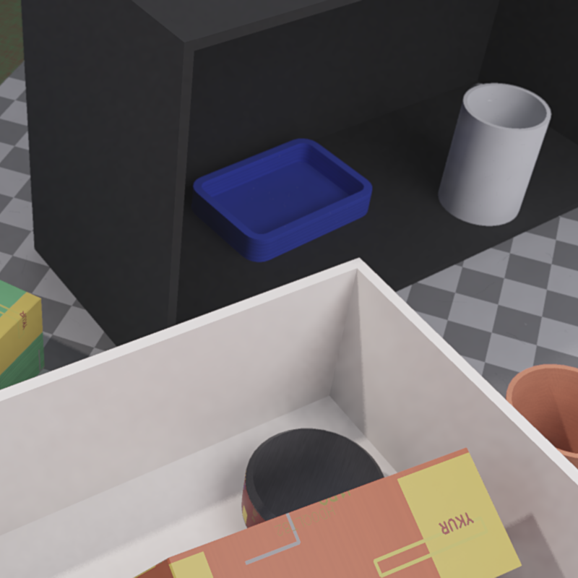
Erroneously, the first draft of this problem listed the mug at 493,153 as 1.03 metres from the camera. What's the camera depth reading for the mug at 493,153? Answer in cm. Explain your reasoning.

True size ≈ 6.5 cm
Edge pixels: (452, 141), (532, 167)
Apparent size = √((532 - 452)² + (167 - 141)²) = 84 px
Focal length ≈ 1070 px
Depth = focal length × true size / apparent size = 1070 × 6.5 / 84 = 82.8 cm
